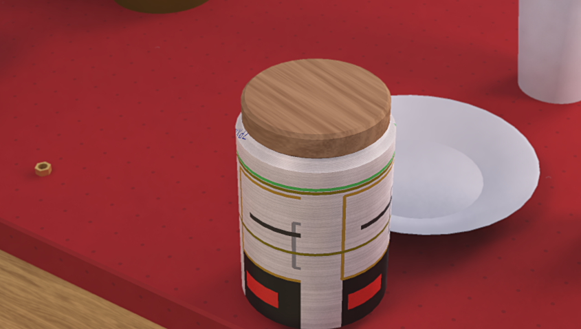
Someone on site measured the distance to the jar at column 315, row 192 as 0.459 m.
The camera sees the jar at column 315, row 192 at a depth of 0.459 m.
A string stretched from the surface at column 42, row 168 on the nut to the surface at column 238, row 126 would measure 0.184 m.
